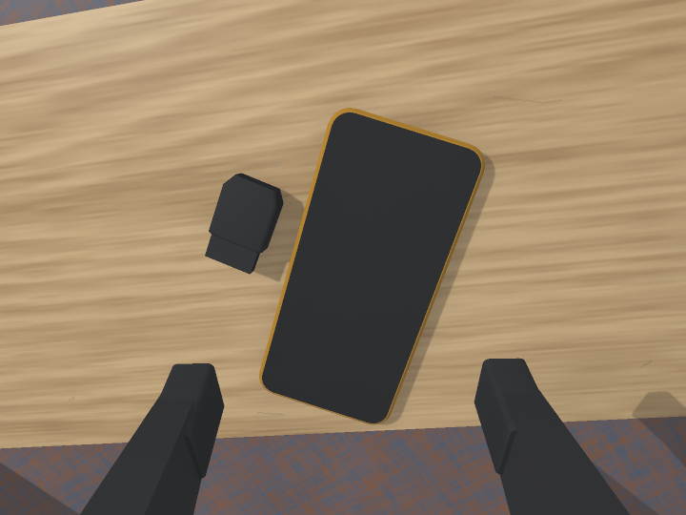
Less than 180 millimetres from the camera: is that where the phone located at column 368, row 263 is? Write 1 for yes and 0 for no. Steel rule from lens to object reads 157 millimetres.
1

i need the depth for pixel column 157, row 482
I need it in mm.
The depth is 60 millimetres.

